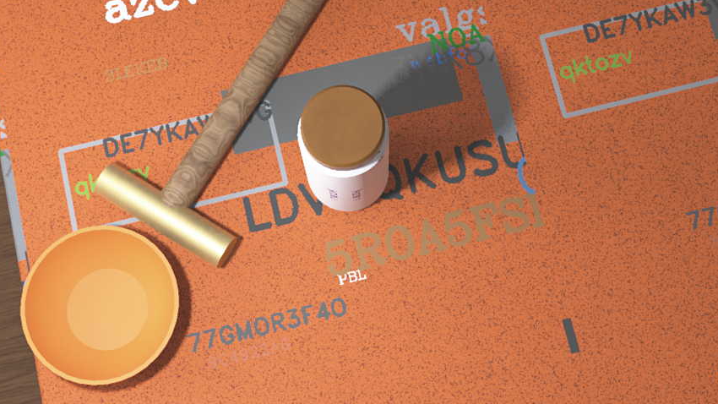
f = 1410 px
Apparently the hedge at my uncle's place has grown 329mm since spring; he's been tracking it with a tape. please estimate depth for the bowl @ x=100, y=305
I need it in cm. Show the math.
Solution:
Actual size ~ 11.3 cm
Edge pixels: (21, 305), (177, 305)
Size in pixels = 177 - 21 = 156 px
Depth = focal length * actual size / size in pixels = 1410 * 11.3 / 156 = 102.1 cm
